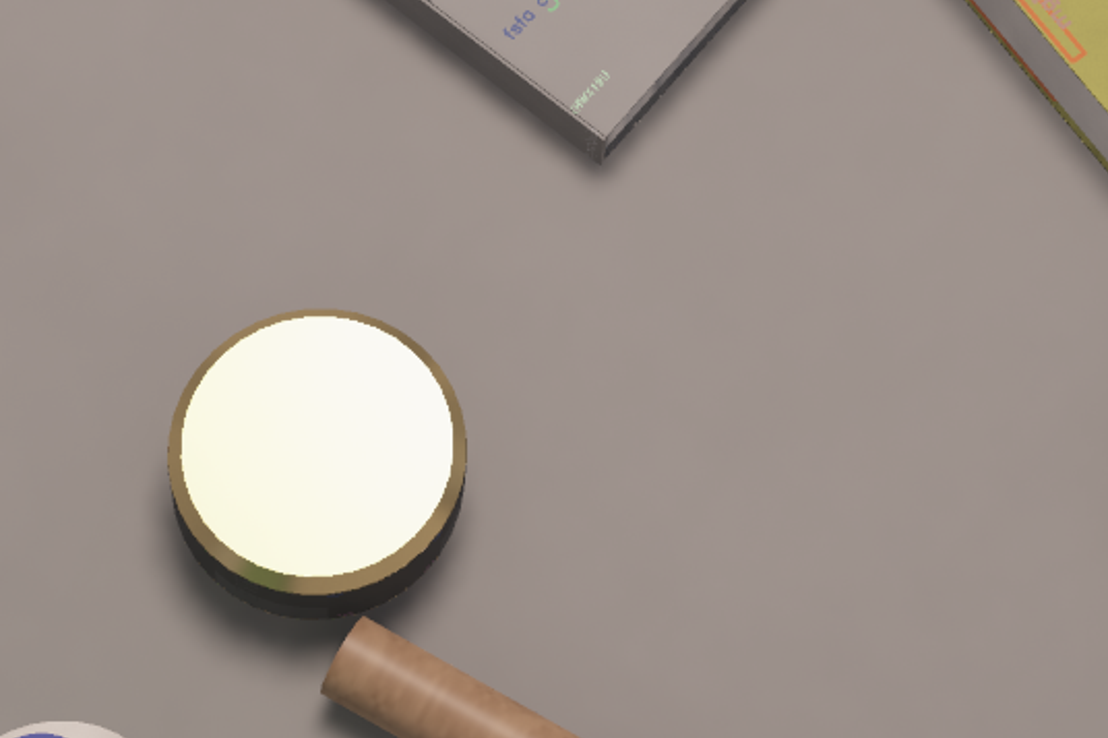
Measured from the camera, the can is 1024 mm away.
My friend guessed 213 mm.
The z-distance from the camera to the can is 1024 mm.
